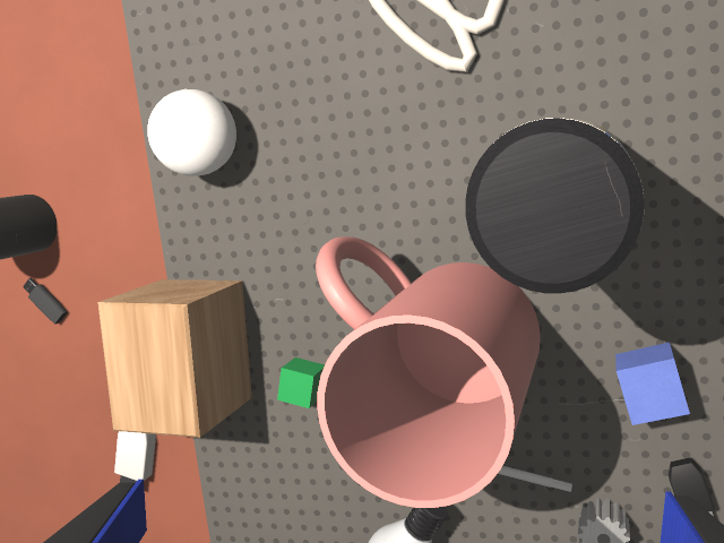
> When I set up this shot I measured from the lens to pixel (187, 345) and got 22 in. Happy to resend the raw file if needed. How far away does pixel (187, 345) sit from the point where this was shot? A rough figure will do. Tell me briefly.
22 in, going by the figure you gave.
